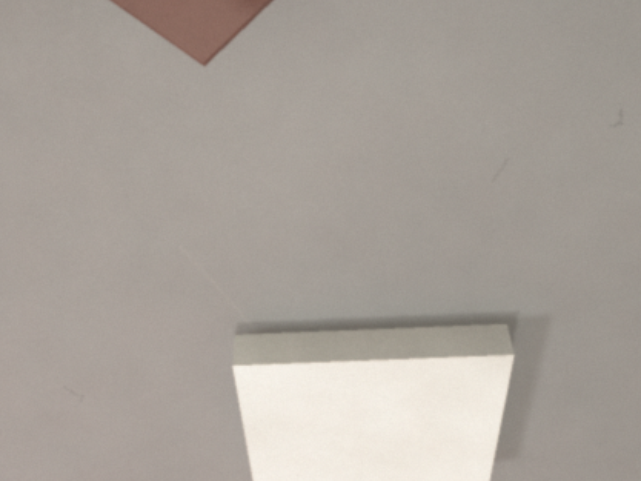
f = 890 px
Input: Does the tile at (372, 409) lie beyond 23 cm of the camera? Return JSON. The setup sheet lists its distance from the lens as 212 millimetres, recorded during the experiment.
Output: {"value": false}
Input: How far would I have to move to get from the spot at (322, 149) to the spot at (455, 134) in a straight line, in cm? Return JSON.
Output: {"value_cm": 2.5}
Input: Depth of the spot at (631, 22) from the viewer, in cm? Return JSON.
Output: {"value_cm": 14.5}
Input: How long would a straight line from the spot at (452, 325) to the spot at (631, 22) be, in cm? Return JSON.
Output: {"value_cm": 8.3}
